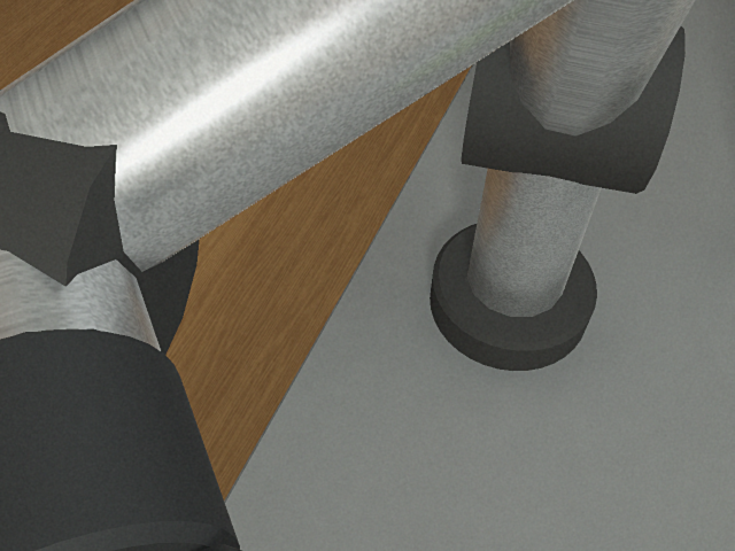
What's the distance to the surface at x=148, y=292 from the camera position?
Roughly 239 millimetres.
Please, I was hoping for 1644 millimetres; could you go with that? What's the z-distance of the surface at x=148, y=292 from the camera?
Close to 239 millimetres.
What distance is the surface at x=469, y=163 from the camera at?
The camera is 420 millimetres from the surface at x=469, y=163.
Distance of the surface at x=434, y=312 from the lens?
Close to 549 millimetres.
